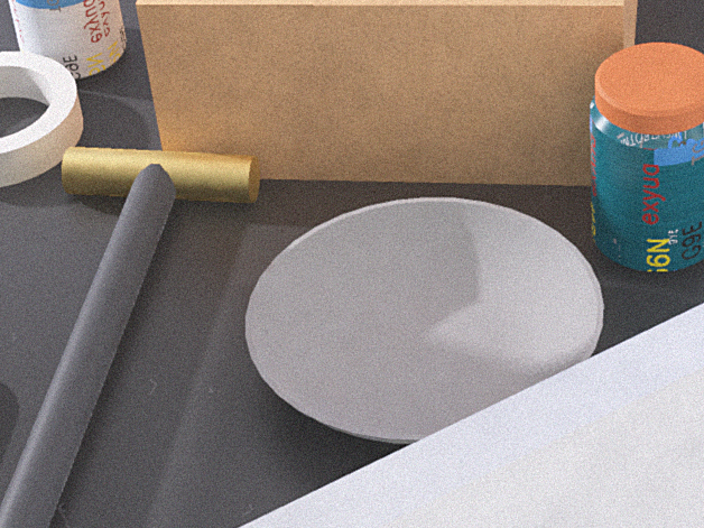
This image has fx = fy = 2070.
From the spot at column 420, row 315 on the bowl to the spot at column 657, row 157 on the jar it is 0.15 m.
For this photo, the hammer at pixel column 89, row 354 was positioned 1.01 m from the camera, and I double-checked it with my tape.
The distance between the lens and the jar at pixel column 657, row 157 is 1 m.
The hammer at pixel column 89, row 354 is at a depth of 1.01 m.
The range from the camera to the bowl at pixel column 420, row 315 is 1.04 m.
